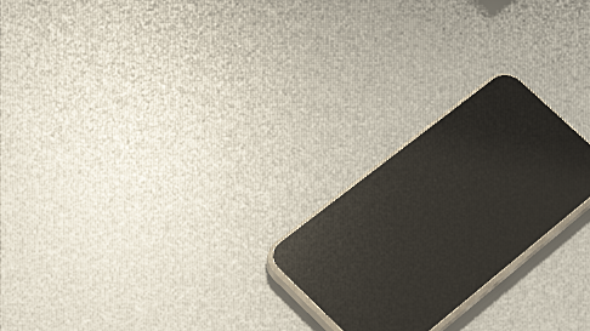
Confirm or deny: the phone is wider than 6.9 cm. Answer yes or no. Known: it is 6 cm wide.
No

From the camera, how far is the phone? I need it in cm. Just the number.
80.3

